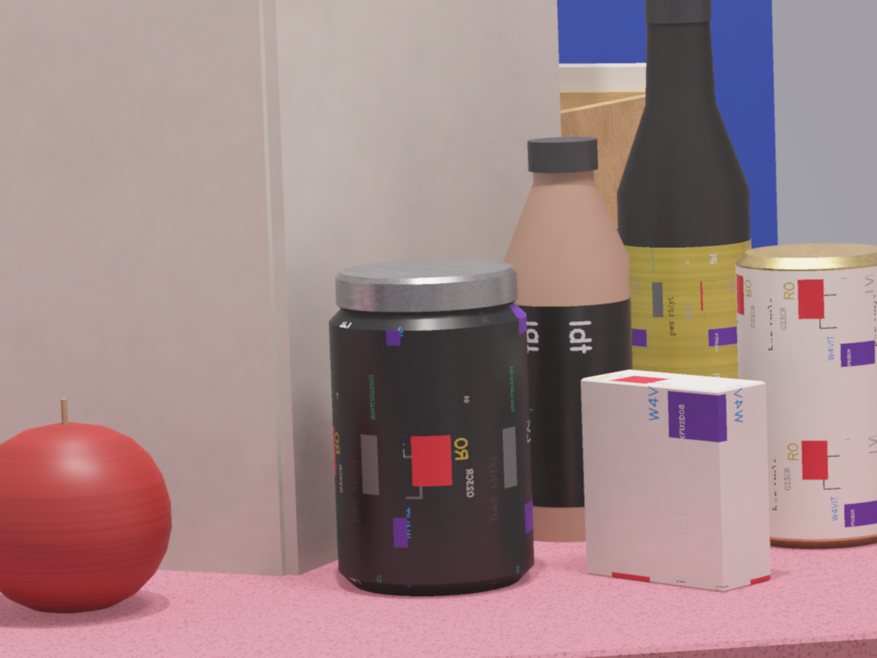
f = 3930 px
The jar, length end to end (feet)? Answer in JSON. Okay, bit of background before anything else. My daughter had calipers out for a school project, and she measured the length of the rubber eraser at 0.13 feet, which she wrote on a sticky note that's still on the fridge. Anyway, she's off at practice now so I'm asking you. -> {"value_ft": 0.5}
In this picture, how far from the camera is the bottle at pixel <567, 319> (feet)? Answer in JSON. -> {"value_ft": 5.5}
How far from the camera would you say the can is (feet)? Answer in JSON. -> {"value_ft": 5.3}
